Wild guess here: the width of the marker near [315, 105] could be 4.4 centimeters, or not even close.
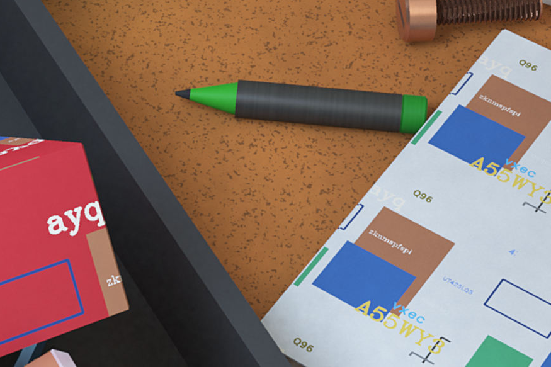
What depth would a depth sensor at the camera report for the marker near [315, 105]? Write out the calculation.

Real size: about 1.8 cm
Edges: (299, 123), (302, 85)
Apparent size = sqrt((302 - 299)^2 + (123 - 85)^2) = 38 px
Focal length: about 1890 px
Depth = focal length * real size / apparent size = 1890 * 1.8 / 38 = 89.5 cm
